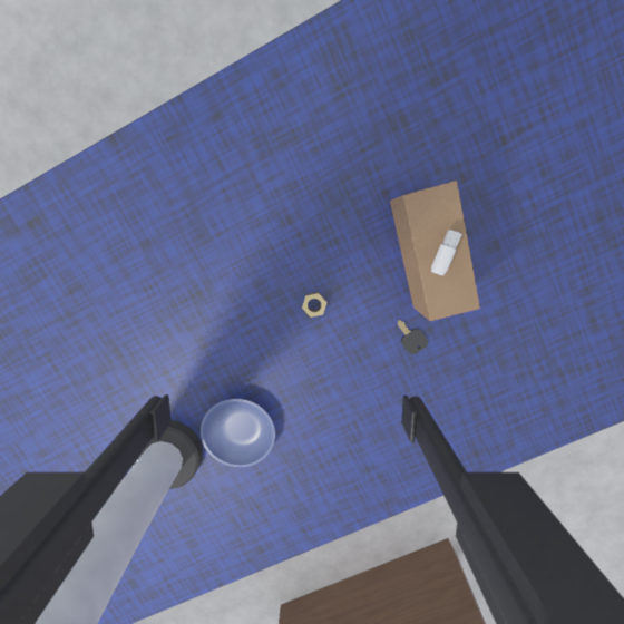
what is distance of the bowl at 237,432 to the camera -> 49.6 centimeters
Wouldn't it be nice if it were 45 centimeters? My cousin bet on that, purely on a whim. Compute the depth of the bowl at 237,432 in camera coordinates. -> 49.6 centimeters
